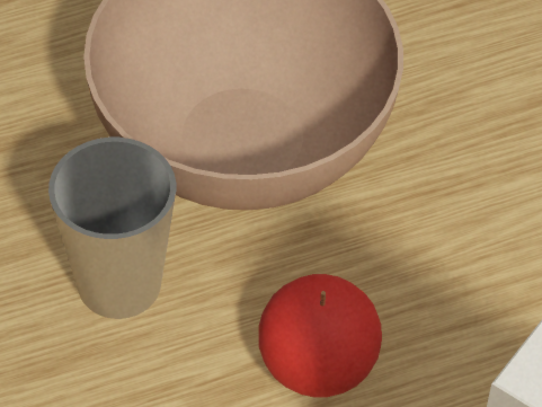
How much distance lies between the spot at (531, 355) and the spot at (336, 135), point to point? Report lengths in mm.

Approximately 415 mm

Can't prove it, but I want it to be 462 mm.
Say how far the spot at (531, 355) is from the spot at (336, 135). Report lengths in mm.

Approximately 415 mm

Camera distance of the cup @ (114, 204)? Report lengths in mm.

Approximately 1052 mm

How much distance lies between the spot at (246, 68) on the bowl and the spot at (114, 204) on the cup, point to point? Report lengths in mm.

Approximately 147 mm

